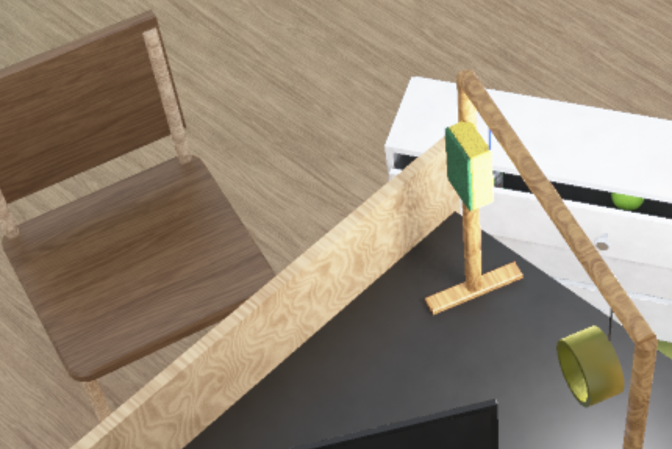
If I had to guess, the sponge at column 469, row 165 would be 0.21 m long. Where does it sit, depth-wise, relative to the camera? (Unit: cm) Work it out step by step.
Actual span: about 12.0 cm
Opposite edges: (466, 122), (472, 208)
Apparent span = sqrt((472 - 466)^2 + (208 - 122)^2) = 86 px
Focal length: about 1460 px
Depth = focal length * actual span / apparent span = 1460 * 12.0 / 86 = 203.7 cm
